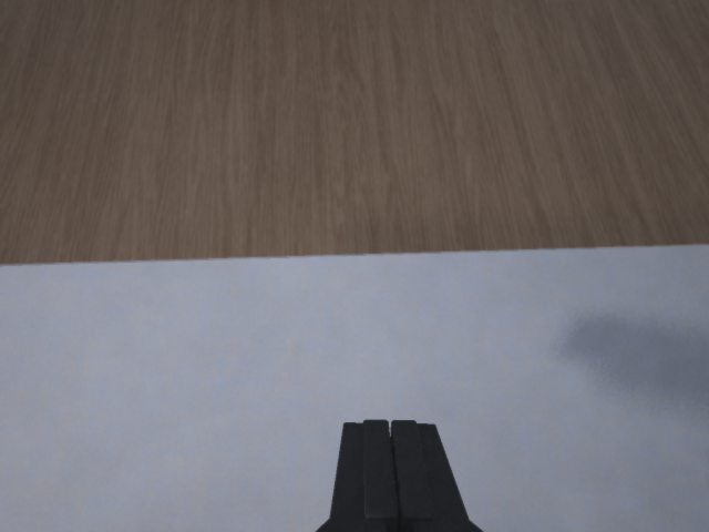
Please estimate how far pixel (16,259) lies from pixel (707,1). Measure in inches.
Around 104.4 inches

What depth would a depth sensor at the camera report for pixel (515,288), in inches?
Around 9.5 inches

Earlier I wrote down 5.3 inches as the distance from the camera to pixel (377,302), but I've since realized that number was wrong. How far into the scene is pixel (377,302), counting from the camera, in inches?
Around 9.1 inches

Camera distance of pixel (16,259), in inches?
Around 42.4 inches

